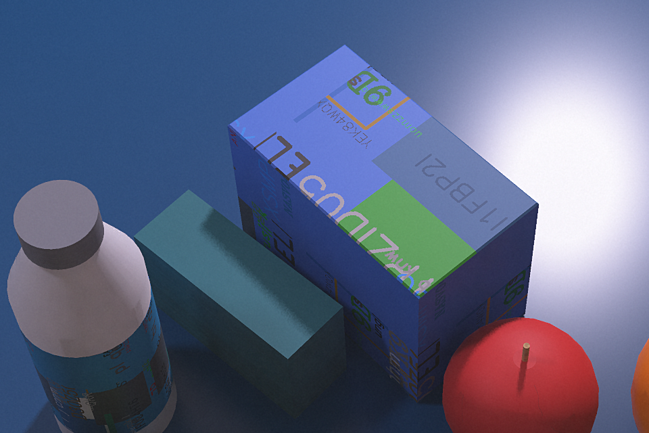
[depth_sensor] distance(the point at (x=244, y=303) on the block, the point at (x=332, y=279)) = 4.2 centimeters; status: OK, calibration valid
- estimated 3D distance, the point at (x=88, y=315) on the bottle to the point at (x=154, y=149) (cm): 18.8
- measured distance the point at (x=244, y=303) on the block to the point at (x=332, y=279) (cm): 4.2
